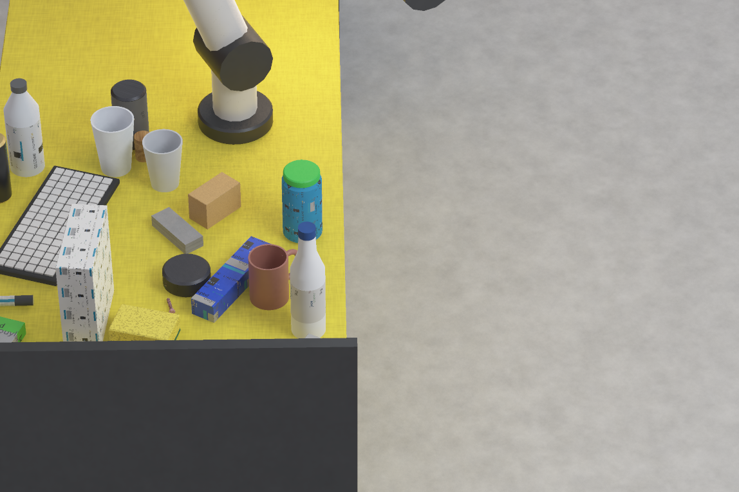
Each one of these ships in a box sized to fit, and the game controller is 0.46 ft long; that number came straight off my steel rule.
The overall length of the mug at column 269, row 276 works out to 0.4 ft.
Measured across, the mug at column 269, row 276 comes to 0.2 ft.
